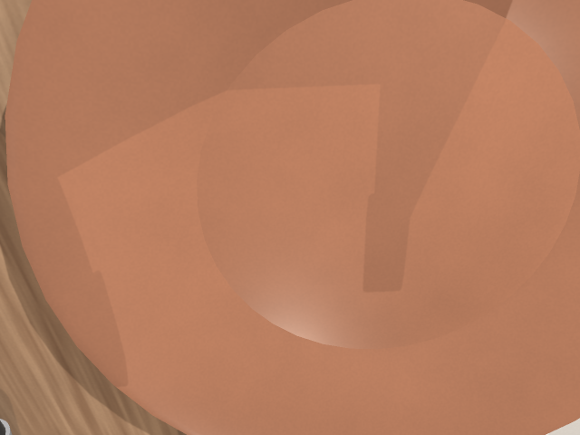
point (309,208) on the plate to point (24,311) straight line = 3.6 inches
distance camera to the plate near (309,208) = 4.7 inches
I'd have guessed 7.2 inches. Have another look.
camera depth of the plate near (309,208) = 4.7 inches
